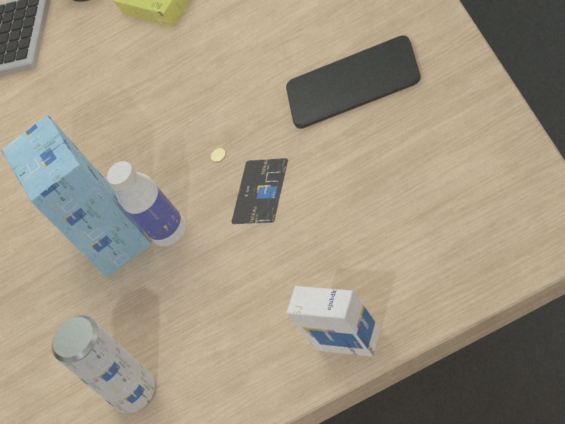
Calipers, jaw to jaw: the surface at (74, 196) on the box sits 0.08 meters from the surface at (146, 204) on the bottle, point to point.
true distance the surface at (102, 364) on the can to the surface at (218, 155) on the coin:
0.33 meters
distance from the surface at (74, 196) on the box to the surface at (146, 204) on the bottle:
0.08 meters
